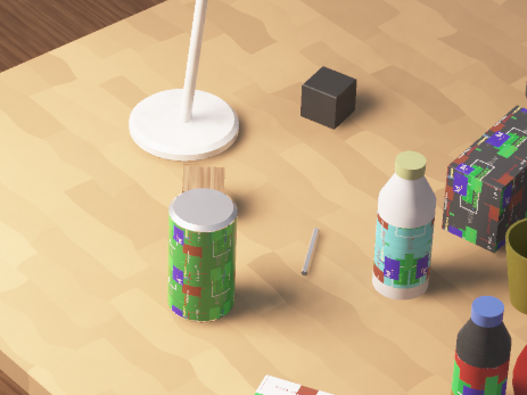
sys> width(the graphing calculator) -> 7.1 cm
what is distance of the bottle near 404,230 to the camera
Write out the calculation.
True size ≈ 5.5 cm
Edge pixels: (377, 223), (433, 228)
Size in the image = sqrt((433 - 377)^2 + (228 - 223)^2) = 56 px
Focal length ≈ 2640 px
Distance = focal length * true size / size in the image = 2640 * 5.5 / 56 = 259.3 cm
